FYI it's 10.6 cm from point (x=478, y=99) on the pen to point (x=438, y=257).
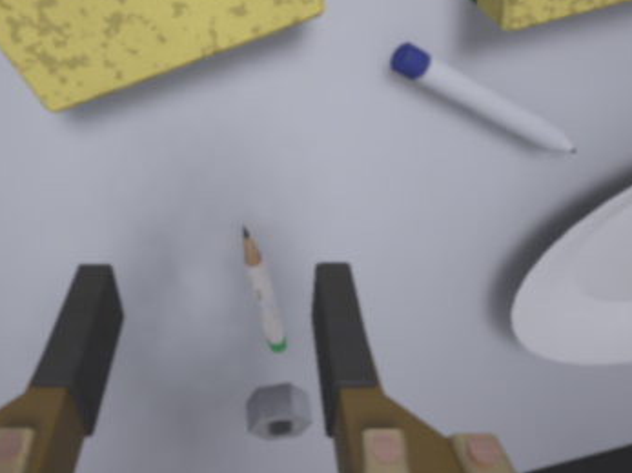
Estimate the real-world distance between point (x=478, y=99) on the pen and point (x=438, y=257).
10.6 cm
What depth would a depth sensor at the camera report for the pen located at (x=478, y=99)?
roughly 18 cm
